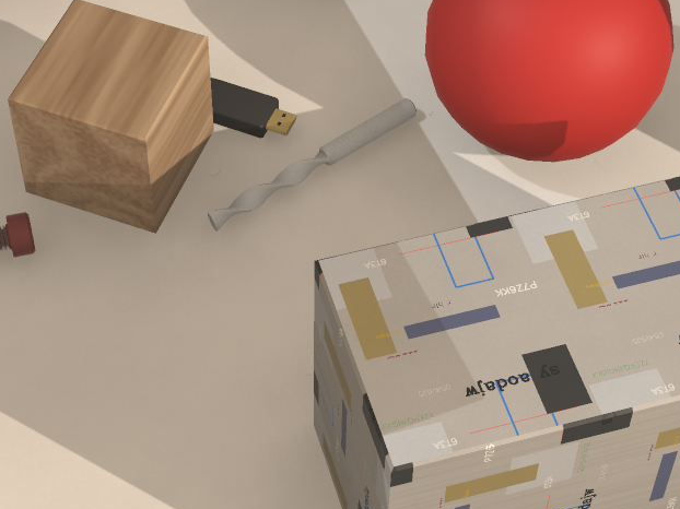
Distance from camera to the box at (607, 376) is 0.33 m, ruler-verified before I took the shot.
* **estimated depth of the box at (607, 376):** 0.33 m
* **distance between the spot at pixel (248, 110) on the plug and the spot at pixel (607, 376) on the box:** 0.145 m
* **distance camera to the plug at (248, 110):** 0.443 m
